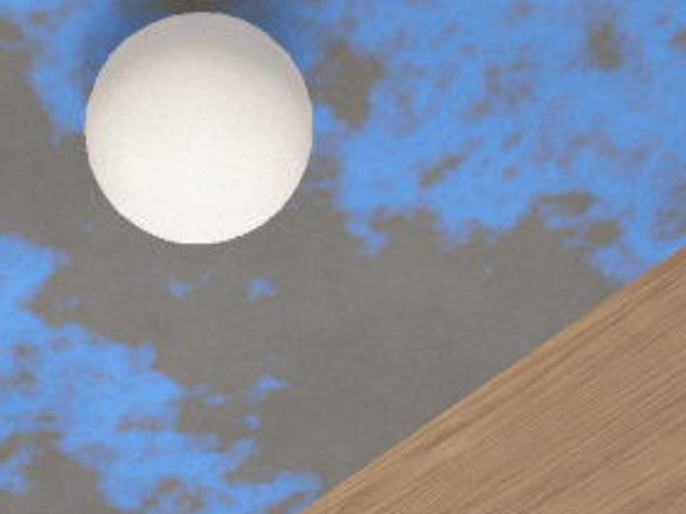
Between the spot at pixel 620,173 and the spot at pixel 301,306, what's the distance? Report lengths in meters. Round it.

approx. 0.1 meters

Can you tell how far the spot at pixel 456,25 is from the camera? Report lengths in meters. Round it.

approx. 0.33 meters

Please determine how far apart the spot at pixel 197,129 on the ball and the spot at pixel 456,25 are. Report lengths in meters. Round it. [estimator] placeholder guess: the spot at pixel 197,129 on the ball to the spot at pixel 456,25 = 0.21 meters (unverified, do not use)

approx. 0.09 meters

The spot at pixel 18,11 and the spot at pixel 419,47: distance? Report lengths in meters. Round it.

approx. 0.11 meters

